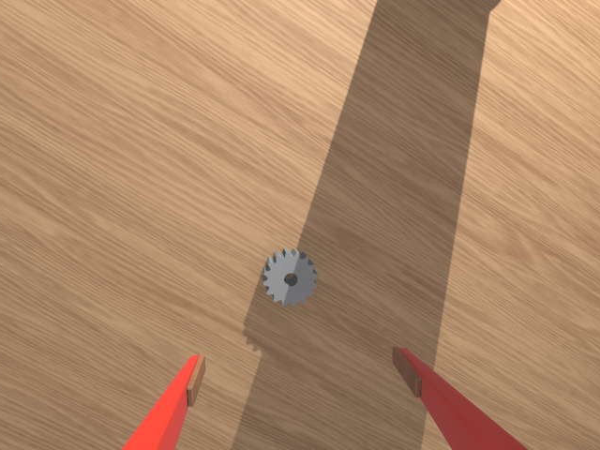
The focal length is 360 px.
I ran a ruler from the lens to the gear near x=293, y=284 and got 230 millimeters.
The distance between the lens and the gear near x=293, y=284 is 230 millimeters.
